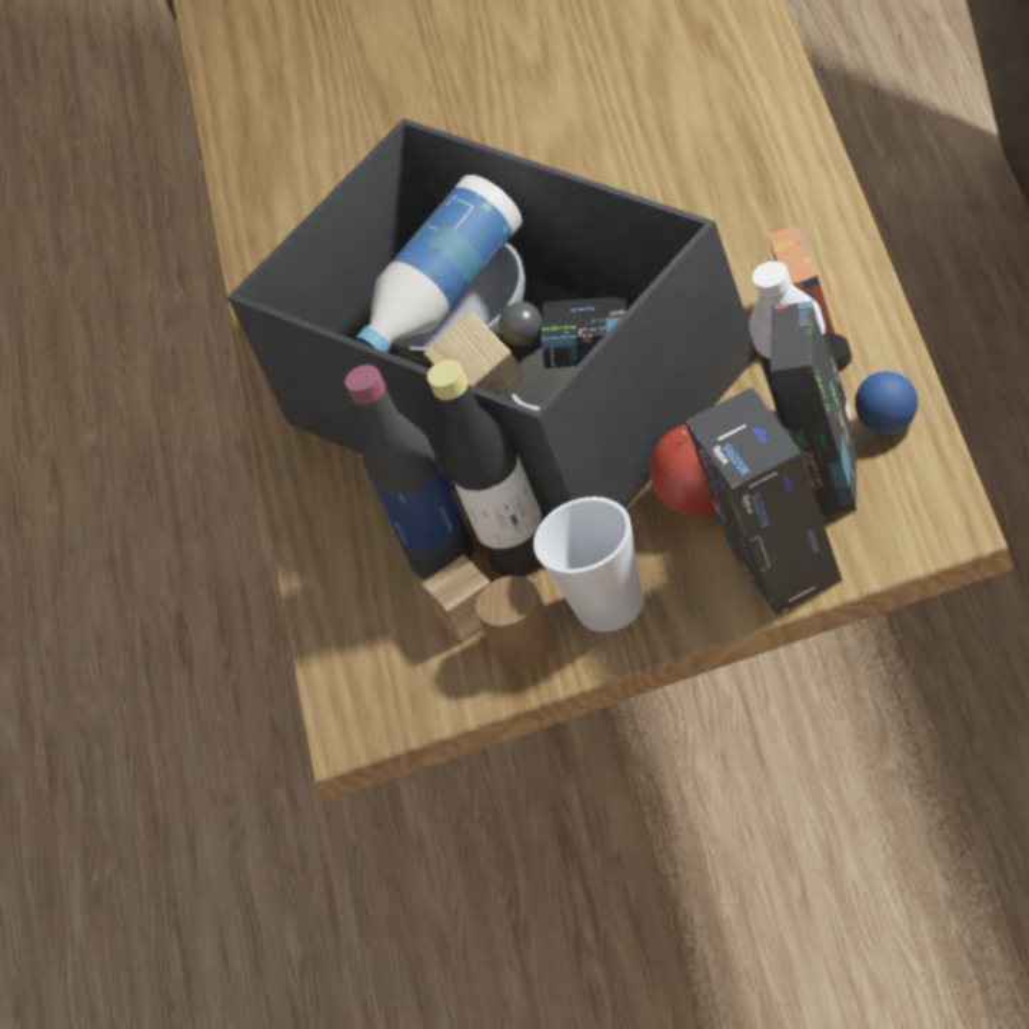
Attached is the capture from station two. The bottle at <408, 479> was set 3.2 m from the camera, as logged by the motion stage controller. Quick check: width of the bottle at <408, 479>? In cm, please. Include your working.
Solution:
Distance = 320.0 cm (from the question)
Edges: (371, 482), (434, 454)
Size in the image = sqrt((434 - 371)^2 + (482 - 454)^2) = 69 px
Focal length: about 3330 px
Actual size = distance * size in the image / focal length = 320.0 * 69 / 3330 = 6.6 cm
